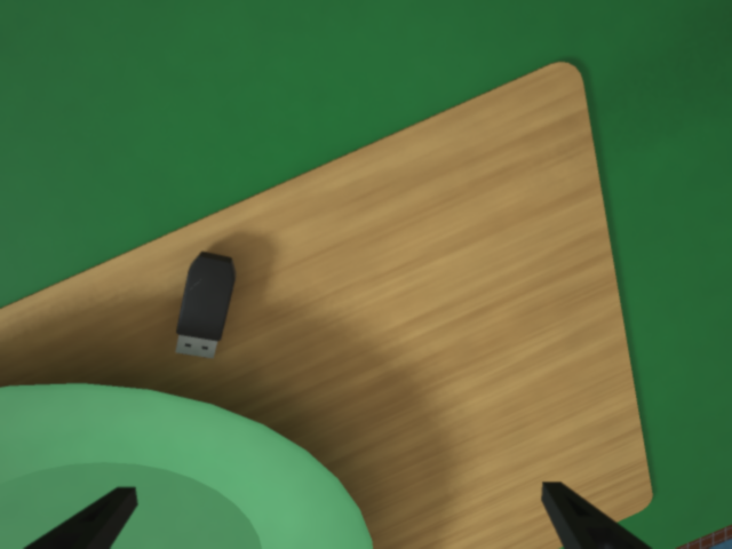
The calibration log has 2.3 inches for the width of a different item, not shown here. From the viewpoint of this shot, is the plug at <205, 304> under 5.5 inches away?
No
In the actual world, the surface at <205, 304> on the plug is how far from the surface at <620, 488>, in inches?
9.9
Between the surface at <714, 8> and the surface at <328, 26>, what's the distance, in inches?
5.6
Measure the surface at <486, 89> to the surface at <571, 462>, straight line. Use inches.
7.8
